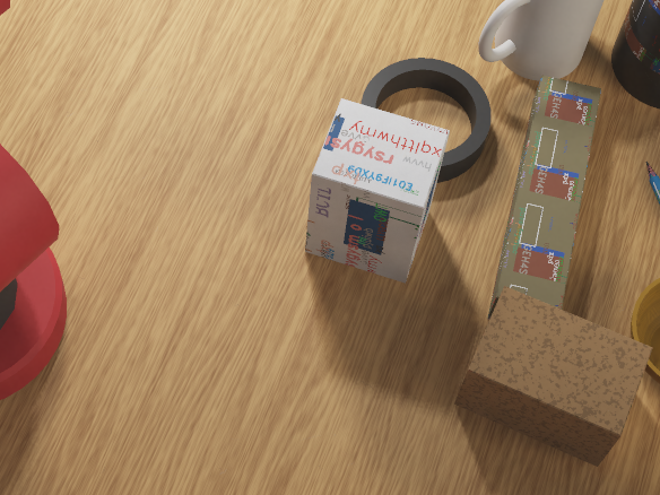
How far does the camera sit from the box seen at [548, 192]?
93.8 cm
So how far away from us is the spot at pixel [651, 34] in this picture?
96.5 cm
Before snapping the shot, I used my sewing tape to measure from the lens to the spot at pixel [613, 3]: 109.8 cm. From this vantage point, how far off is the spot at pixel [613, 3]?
109.8 cm
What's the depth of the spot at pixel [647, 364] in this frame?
90.3 cm
